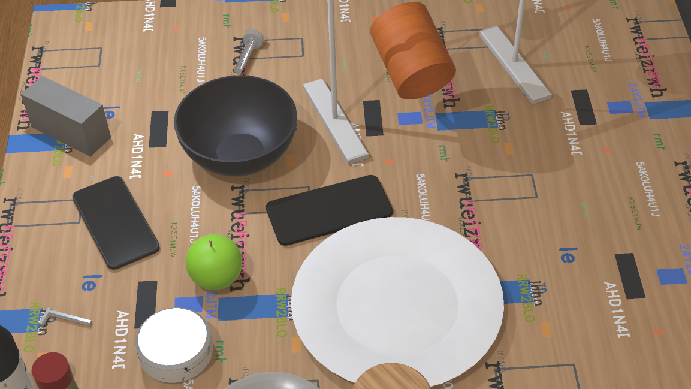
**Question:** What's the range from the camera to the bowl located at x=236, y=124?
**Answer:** The distance from the camera to the bowl located at x=236, y=124 is 5 ft.

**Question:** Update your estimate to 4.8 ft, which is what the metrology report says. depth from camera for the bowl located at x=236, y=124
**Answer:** Relative to the camera, the bowl located at x=236, y=124 sits at a depth of 4.8 ft.

